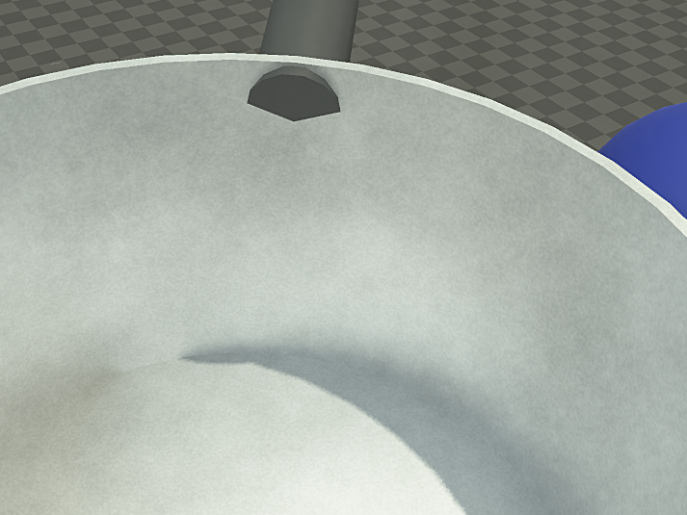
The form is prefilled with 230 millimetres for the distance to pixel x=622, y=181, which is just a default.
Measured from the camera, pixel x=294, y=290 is 239 millimetres away.
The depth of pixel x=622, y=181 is 170 millimetres.
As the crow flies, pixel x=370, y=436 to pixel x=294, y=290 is 43 millimetres.
